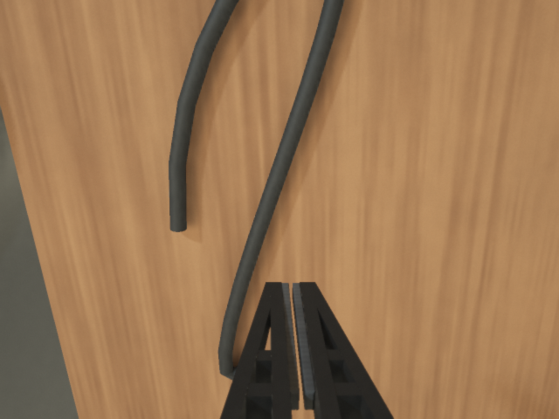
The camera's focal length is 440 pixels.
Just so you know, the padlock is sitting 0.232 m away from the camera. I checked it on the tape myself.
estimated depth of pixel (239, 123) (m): 0.17
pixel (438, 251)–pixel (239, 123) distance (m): 0.1
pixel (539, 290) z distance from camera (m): 0.195
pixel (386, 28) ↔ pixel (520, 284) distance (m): 0.124
